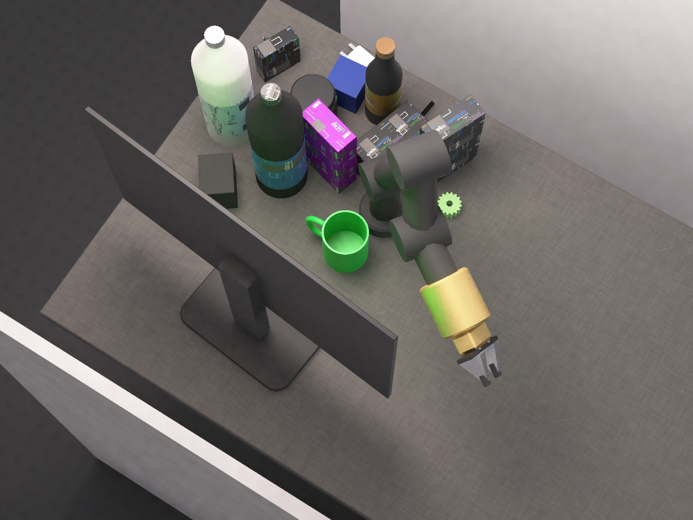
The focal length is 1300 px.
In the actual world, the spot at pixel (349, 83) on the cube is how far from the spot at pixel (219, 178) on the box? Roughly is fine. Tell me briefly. Just about 28 centimetres.
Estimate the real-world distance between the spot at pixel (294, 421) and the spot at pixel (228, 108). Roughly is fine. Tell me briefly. Approximately 51 centimetres.
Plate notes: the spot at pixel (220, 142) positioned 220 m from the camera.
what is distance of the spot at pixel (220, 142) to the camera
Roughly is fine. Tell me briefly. I think there's been a mix-up: it looks like 220 centimetres, not 220 m.
